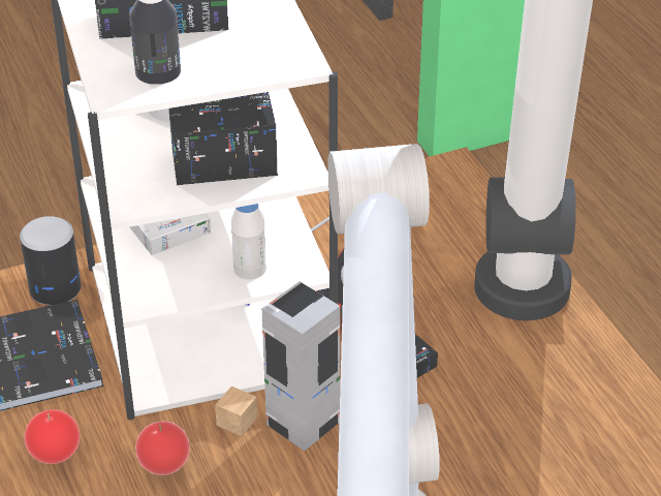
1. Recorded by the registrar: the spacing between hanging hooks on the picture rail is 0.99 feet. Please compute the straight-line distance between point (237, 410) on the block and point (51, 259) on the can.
1.2 feet.
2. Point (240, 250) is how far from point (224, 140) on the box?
0.6 feet.
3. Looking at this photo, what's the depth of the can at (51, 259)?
6.9 feet.
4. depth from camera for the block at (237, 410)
6.4 feet.
